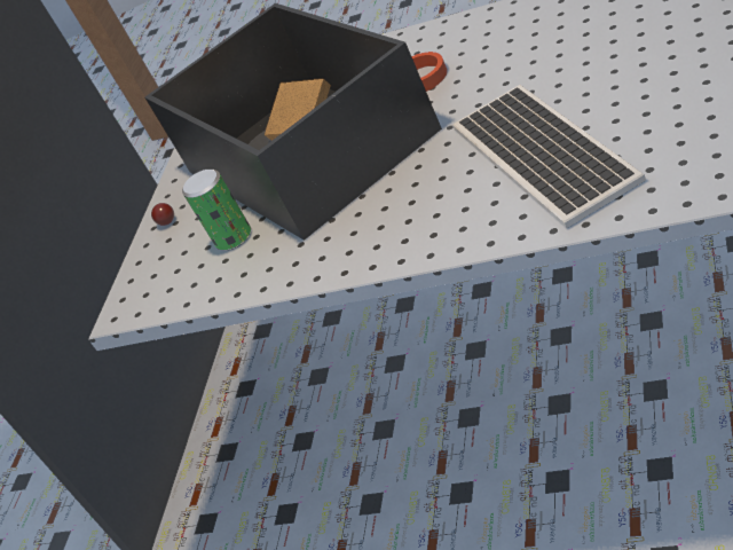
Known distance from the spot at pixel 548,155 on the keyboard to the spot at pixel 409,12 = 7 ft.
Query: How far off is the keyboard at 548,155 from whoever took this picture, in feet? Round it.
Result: 6 ft.
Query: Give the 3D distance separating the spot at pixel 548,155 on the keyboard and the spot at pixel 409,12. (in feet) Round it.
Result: 7 ft.
